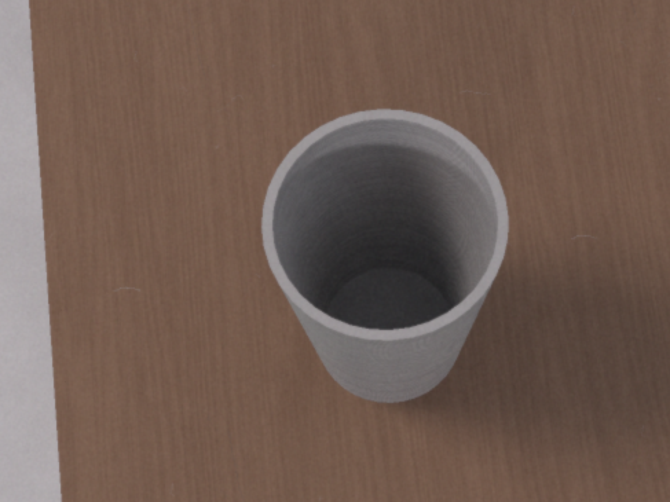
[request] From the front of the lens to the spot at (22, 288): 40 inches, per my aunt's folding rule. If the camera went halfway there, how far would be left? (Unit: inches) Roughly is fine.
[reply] 20 inches
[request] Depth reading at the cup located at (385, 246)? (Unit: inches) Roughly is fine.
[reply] about 25 inches
